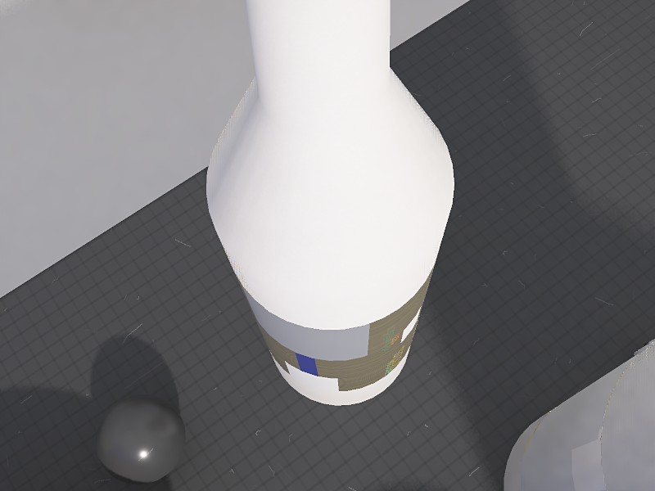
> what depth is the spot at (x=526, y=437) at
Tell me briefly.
34.8 centimetres or so.
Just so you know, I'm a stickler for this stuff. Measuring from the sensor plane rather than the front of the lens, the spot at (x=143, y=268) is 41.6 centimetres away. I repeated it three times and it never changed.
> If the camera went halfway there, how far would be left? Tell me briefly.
That comes to 20.8 centimetres.
